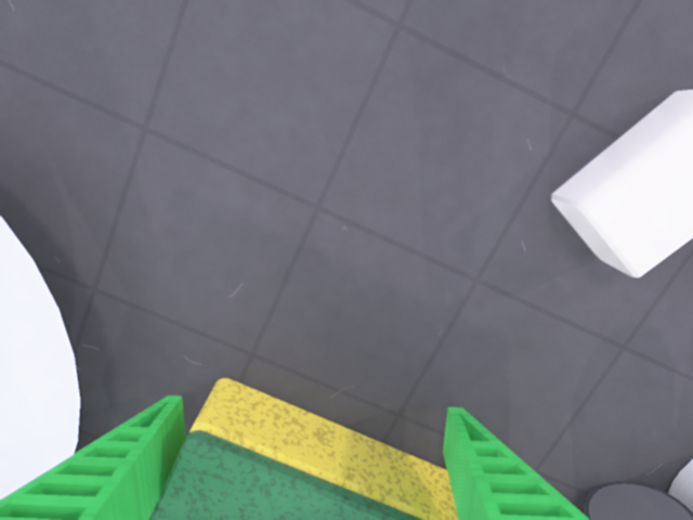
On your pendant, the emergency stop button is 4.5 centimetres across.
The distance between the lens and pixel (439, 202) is 13.5 centimetres.
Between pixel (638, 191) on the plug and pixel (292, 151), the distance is 9.1 centimetres.
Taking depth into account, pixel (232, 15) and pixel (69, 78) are 5 centimetres apart.
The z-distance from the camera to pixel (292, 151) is 13.1 centimetres.
